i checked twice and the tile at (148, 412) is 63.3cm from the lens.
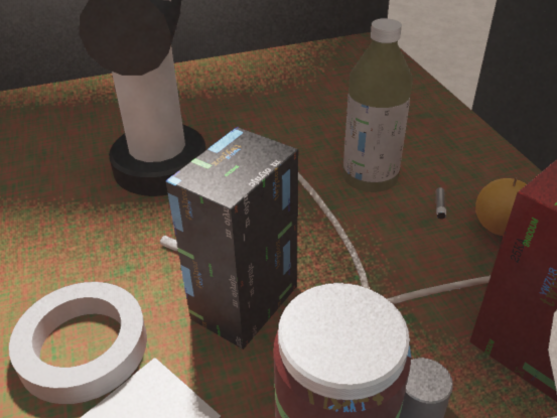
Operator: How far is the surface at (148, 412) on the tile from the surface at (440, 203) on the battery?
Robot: 51.1cm
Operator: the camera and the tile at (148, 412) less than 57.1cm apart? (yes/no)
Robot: no
